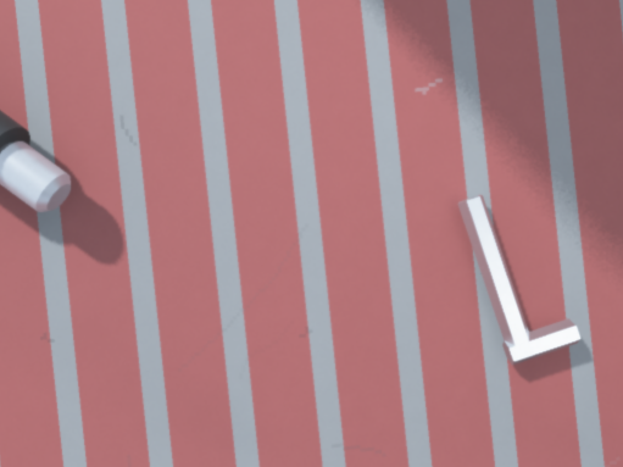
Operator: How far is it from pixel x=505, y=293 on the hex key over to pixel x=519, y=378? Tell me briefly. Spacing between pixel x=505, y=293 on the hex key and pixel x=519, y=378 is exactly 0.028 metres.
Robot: The Euclidean distance from pixel x=505, y=293 on the hex key to pixel x=519, y=378 measures 0.028 metres.
